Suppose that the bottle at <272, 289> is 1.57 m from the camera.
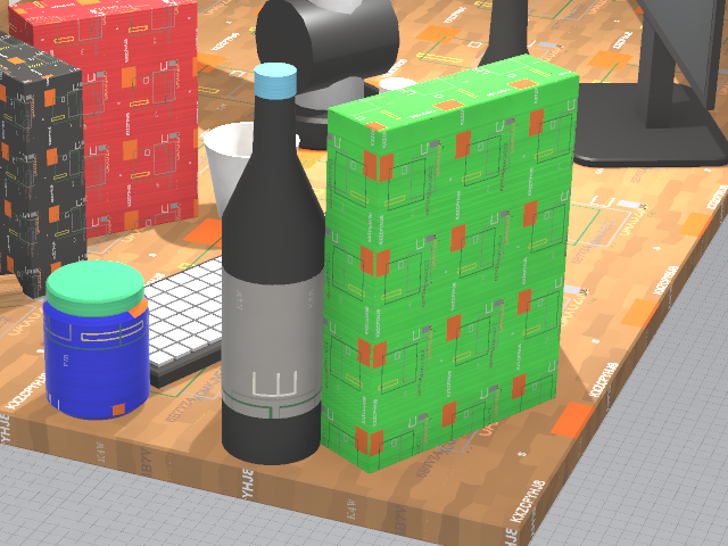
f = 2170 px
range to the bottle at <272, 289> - 1.57 m.
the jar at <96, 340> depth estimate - 1.65 m.
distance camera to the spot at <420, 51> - 2.49 m.
